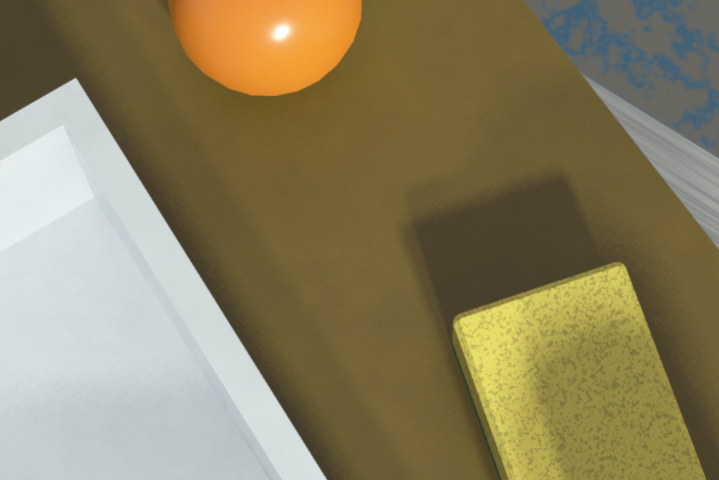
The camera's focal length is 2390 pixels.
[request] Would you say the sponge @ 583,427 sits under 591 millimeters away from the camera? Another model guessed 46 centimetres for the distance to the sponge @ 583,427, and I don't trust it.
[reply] no
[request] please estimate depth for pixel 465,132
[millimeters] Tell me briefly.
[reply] It's 789 millimeters away.
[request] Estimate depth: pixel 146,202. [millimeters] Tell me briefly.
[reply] I'd say 706 millimeters.
